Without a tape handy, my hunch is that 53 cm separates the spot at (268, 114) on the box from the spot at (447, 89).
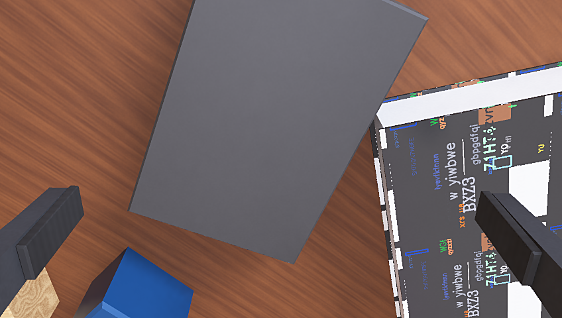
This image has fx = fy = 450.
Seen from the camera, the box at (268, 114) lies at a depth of 14 cm.
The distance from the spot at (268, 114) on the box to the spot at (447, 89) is 7 cm.
